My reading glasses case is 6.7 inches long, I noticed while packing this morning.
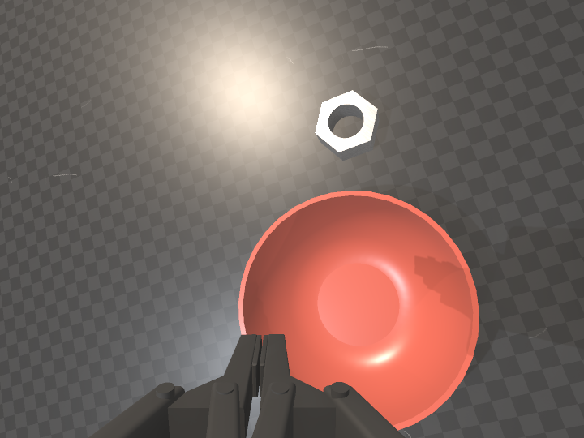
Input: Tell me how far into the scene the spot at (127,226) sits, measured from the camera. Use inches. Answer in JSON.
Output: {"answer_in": 13}
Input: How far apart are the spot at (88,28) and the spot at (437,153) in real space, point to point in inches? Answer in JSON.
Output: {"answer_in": 13}
